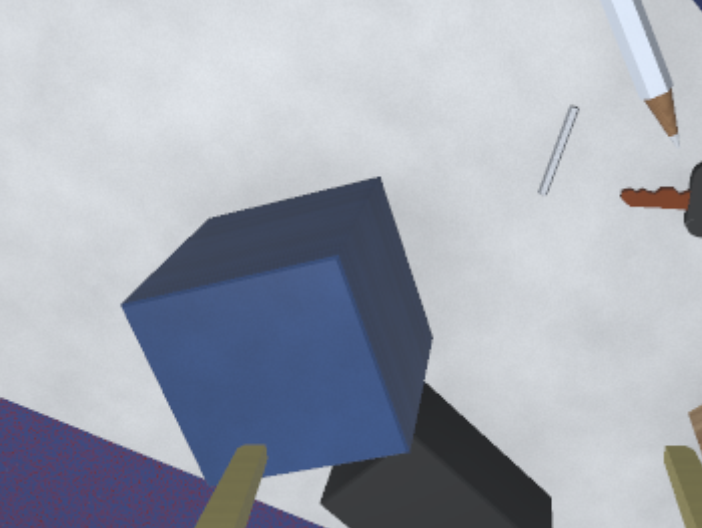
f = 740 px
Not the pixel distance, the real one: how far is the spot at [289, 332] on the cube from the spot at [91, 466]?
About 63.1 in.
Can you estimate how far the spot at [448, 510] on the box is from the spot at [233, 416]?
About 3.5 in.
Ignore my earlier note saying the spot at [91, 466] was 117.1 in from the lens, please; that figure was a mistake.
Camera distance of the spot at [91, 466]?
About 65.6 in.
